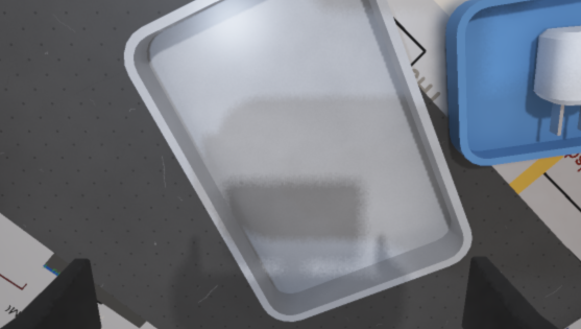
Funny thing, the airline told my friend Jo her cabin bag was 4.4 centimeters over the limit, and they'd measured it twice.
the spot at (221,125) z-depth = 20.5 centimeters
